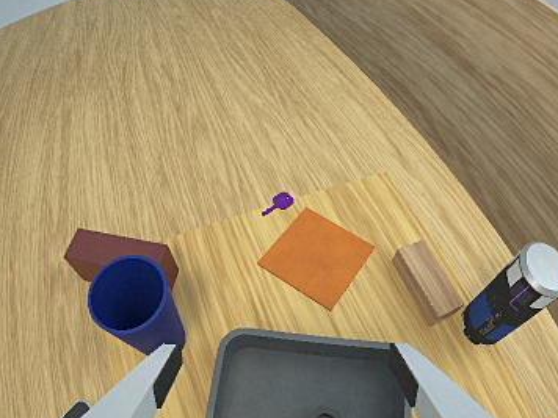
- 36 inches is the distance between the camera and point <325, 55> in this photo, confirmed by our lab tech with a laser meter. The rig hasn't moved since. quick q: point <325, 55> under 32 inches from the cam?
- no
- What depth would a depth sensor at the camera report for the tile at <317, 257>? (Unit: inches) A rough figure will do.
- 22 inches
